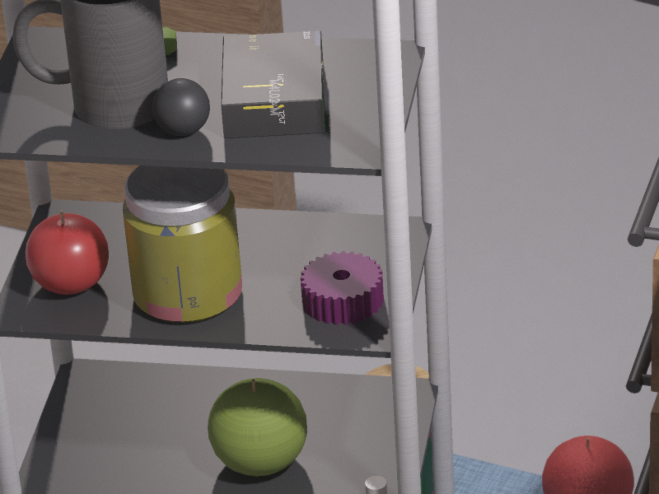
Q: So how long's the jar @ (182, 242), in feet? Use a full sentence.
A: The span of the jar @ (182, 242) along its longest direction is 0.4 ft.
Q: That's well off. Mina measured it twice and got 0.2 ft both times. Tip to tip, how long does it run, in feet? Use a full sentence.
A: Along its longest axis, the jar @ (182, 242) measures 0.2 ft.
